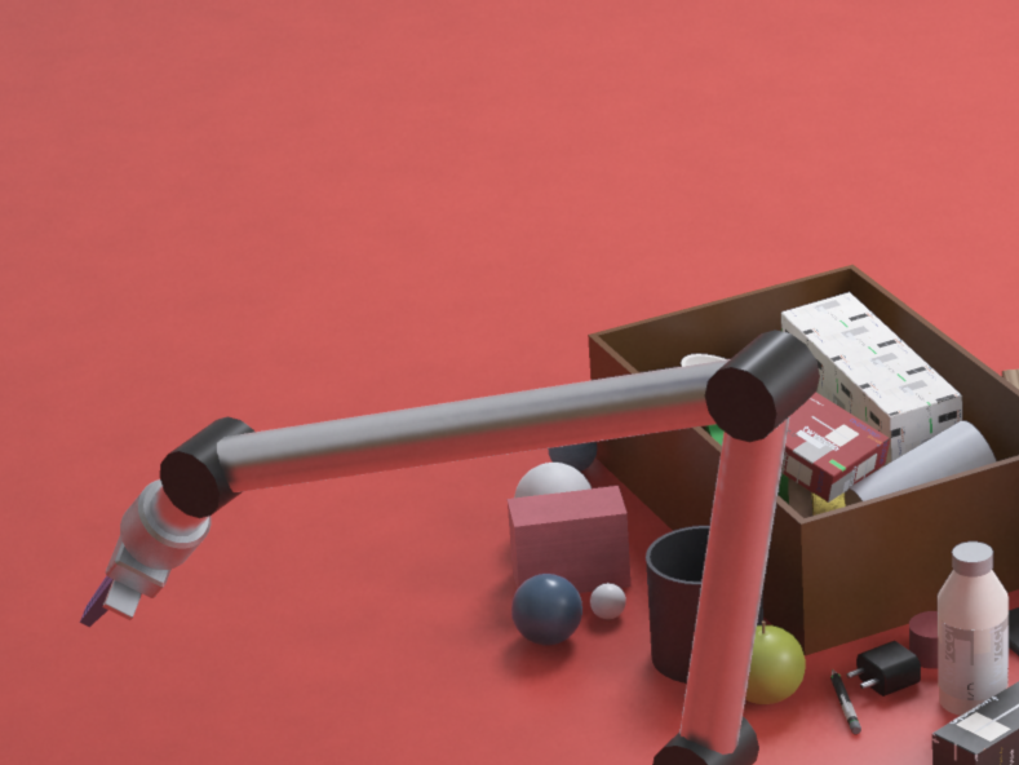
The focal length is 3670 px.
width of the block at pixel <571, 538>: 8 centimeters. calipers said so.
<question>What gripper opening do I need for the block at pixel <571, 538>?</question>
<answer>8 centimeters.</answer>
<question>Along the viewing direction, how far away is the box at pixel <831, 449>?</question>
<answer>251 centimeters.</answer>
